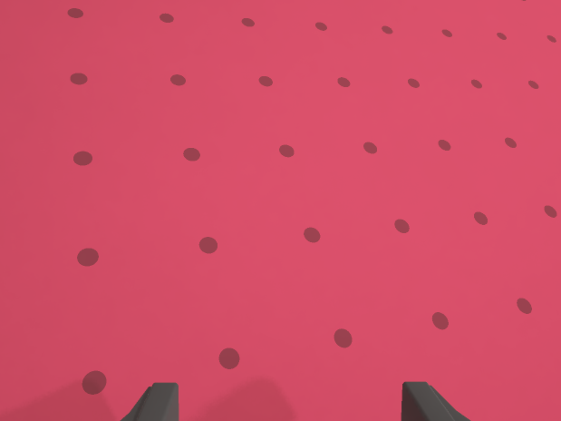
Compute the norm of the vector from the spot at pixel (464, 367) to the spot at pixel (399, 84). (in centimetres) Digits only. 17.7
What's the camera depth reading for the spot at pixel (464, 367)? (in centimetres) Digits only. 21.6
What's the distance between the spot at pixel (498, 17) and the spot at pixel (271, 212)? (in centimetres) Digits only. 28.1
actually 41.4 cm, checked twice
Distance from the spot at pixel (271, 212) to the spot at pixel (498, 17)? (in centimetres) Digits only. 41.4
